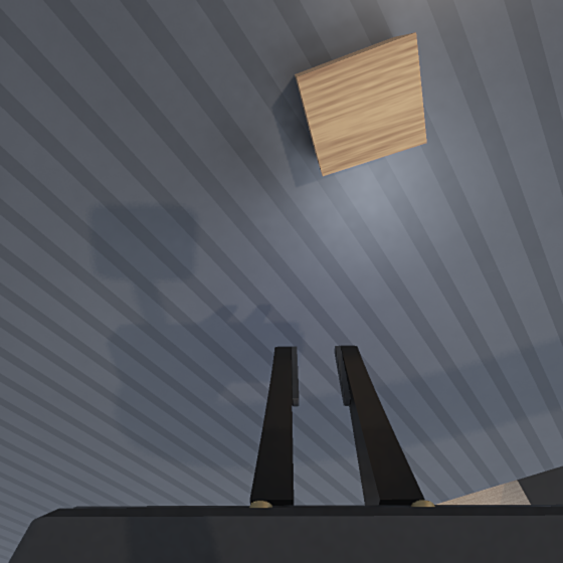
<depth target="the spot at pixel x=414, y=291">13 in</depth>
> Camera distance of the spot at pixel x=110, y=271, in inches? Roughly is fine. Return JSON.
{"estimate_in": 13}
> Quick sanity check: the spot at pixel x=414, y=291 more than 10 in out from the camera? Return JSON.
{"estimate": true}
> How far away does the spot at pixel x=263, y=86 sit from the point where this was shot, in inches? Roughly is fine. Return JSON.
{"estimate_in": 9}
